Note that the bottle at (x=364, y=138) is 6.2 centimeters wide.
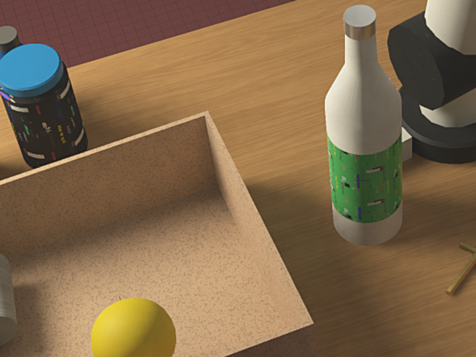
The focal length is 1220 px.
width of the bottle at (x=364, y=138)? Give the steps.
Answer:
Physical size ≈ 6.2 cm (from the question)
No estimate is needed, so the answer is 6.2 cm.
